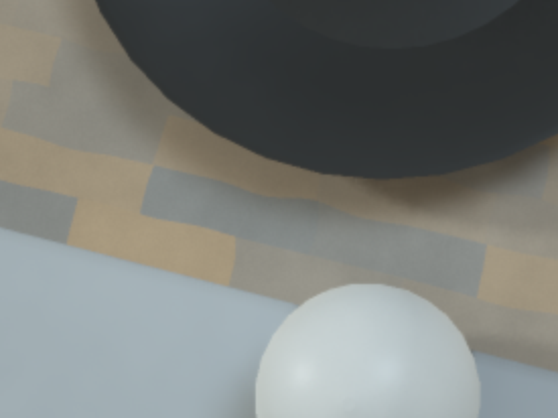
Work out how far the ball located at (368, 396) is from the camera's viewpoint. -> I'd say 281 millimetres.
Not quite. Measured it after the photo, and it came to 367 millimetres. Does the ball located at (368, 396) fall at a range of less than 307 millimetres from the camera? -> no
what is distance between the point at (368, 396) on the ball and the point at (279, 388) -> I get 35 millimetres.
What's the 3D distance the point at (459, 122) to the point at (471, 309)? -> I get 80 millimetres.
